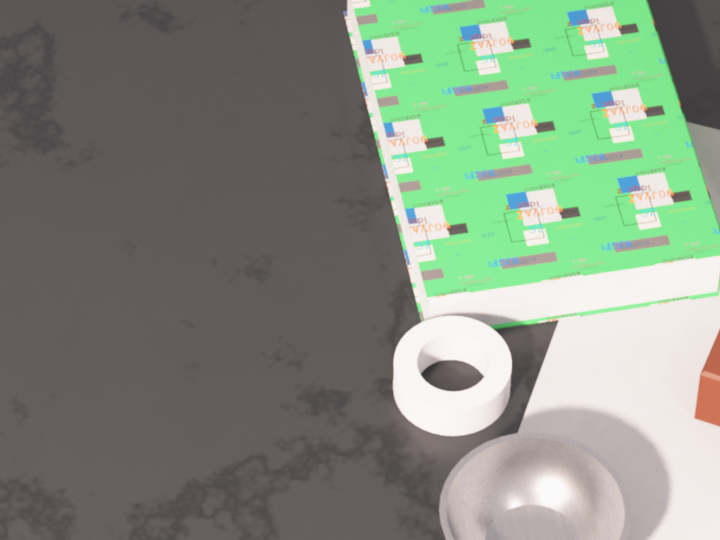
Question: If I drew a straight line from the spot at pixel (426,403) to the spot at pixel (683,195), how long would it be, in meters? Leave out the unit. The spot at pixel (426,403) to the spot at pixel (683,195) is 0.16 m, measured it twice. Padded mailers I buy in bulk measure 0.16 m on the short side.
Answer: 0.16

